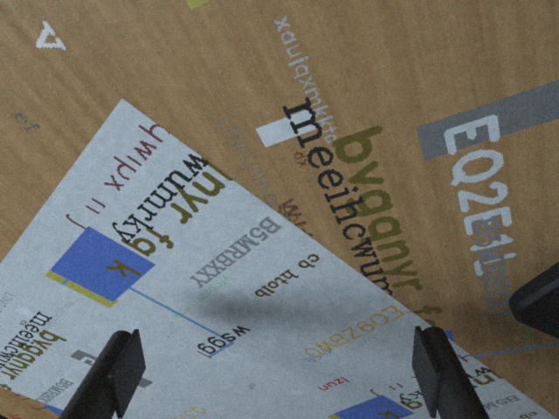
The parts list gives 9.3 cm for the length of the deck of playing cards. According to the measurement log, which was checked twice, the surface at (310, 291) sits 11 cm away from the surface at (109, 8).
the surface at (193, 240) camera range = 14.2 cm
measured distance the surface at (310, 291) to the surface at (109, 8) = 11 cm
